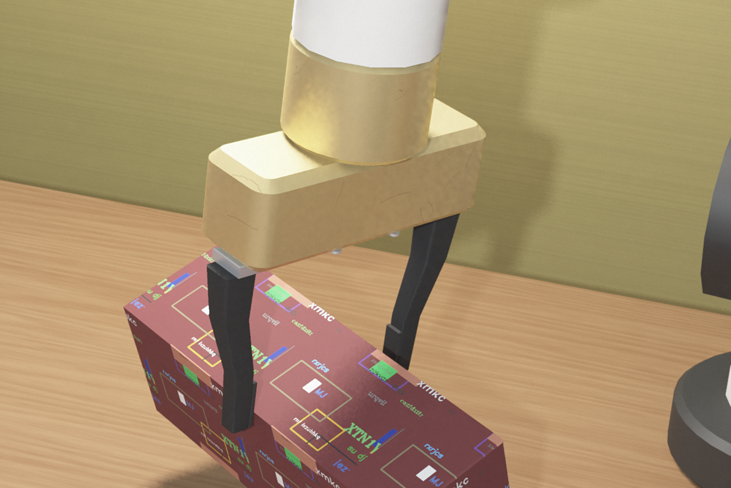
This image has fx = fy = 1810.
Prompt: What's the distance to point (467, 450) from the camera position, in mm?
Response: 781 mm from the camera.

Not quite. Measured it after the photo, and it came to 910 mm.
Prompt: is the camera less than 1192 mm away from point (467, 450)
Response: yes

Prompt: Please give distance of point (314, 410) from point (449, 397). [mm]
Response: Straight line: 276 mm.

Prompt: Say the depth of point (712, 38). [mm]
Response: The depth is 1458 mm.

